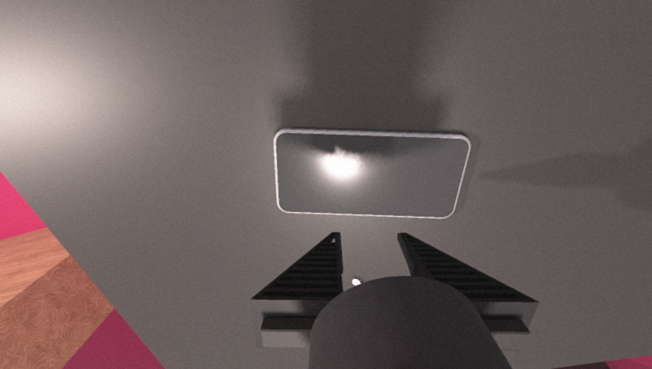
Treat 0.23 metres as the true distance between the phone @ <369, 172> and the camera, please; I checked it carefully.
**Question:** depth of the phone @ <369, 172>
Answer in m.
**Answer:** 0.23 m.

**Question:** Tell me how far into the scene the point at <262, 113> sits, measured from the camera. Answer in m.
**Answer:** About 0.22 m.

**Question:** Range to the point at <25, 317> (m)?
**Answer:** About 0.777 m.

